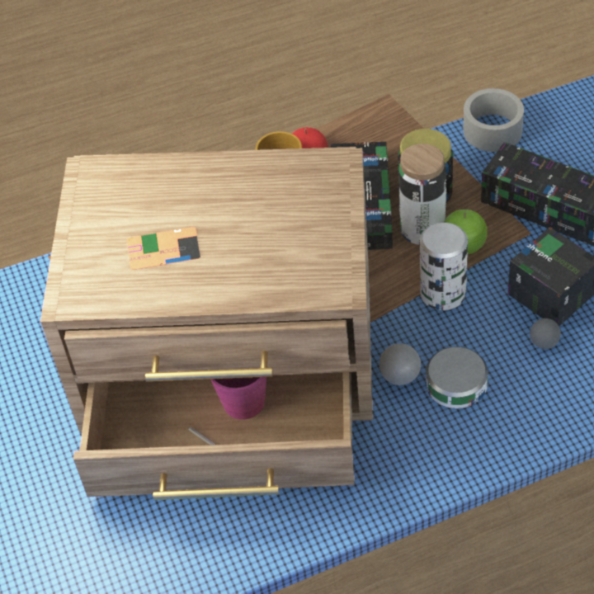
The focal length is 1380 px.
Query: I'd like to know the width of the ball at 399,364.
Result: My estimate is 0.05 metres.
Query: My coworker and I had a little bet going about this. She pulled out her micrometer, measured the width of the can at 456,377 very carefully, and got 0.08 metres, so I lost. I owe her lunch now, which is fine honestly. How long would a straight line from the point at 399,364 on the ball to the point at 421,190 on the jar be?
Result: It comes to 0.26 metres.
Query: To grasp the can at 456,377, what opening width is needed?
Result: I'll go with the given 0.08 metres.
